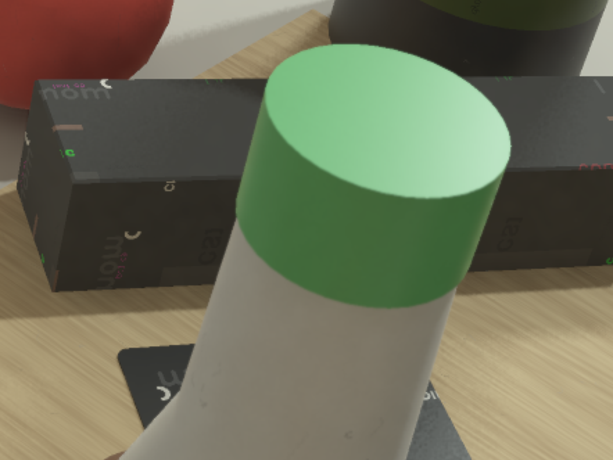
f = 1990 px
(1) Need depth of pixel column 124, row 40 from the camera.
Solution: Roughly 577 mm.
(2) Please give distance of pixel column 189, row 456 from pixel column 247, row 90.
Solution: Roughly 321 mm.
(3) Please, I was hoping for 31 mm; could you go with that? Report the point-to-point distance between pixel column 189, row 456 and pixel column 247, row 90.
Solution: Roughly 321 mm.
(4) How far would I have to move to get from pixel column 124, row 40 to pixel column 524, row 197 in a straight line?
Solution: Roughly 125 mm.
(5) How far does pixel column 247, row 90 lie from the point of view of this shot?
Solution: Roughly 573 mm.
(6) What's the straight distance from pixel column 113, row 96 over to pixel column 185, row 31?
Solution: Roughly 114 mm.
